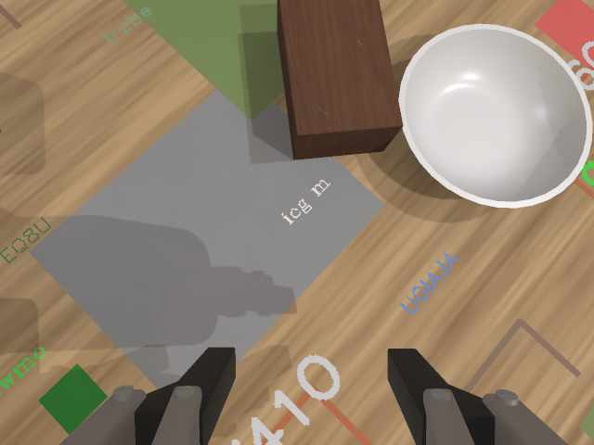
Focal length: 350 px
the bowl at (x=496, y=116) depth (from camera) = 188 mm
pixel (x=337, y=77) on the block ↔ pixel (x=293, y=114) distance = 27 mm
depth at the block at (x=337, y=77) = 157 mm
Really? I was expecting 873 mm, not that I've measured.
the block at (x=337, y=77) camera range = 157 mm
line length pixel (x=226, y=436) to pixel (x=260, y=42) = 200 mm
